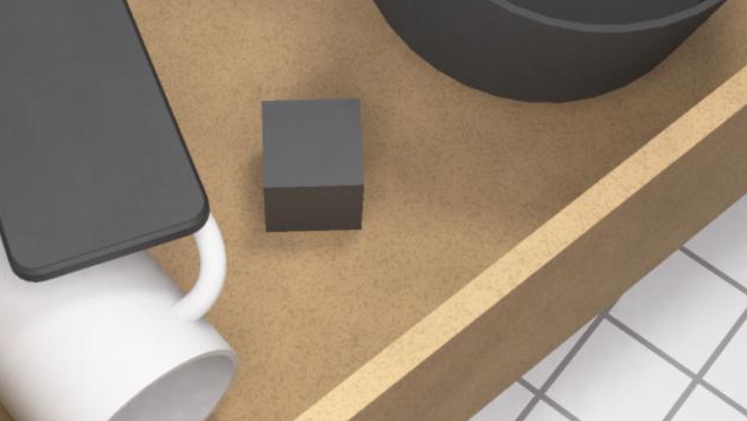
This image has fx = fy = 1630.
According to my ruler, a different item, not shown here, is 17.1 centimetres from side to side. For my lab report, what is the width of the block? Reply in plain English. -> Looks like 4.1 centimetres.
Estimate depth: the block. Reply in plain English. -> It's roughly 67.4 centimetres from the lens.
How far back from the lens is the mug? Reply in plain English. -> Approximately 59.5 centimetres.
